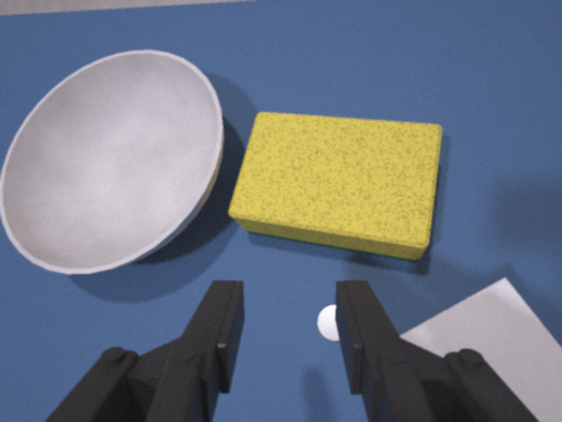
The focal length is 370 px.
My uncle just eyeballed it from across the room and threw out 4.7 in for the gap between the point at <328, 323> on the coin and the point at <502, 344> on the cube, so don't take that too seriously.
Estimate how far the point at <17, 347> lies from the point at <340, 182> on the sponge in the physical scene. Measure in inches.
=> 10
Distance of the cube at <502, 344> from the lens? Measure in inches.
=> 5.6
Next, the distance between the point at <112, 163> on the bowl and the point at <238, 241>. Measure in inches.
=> 5.1
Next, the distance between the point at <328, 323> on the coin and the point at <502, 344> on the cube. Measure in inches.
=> 3.8
